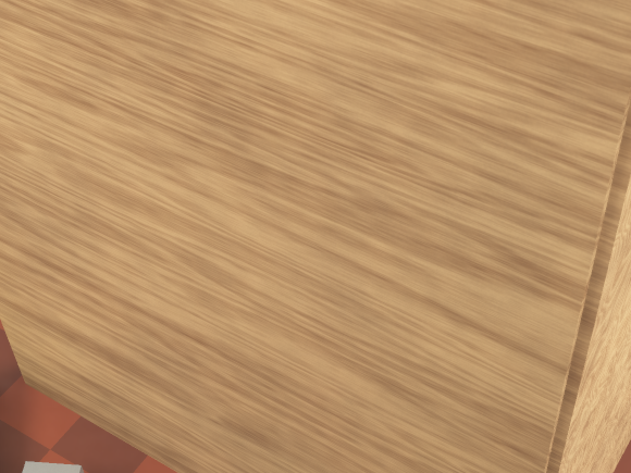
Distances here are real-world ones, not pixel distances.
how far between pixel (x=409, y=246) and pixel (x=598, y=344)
7.9 centimeters
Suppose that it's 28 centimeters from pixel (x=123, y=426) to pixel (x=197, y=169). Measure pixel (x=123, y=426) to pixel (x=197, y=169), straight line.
28 centimeters
